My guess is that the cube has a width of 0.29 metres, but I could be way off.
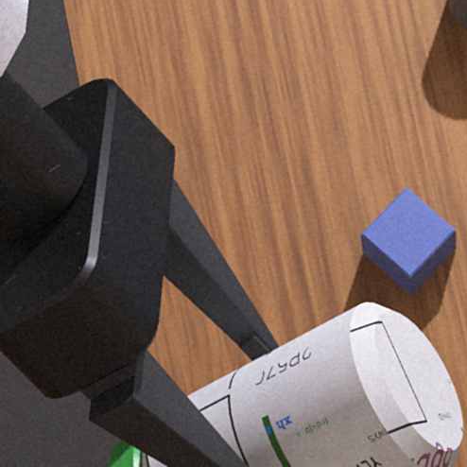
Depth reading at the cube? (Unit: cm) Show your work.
Actual size ≈ 3.4 cm
Endpoints: (380, 214), (437, 267)
Size in the image = sqrt((437 - 380)^2 + (267 - 214)^2) = 78 px
Focal length ≈ 4070 px
Distance from the camera = focal length * actual size / size in the image = 4070 * 3.4 / 78 = 177.4 cm
